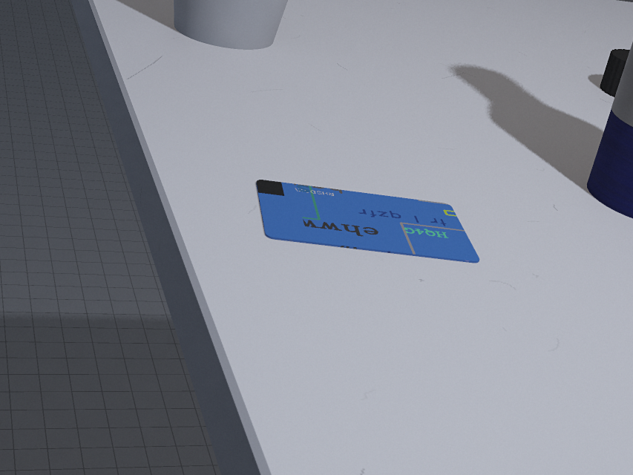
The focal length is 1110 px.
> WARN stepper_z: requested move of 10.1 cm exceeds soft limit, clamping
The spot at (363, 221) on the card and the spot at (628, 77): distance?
Around 15.1 cm, point to point.
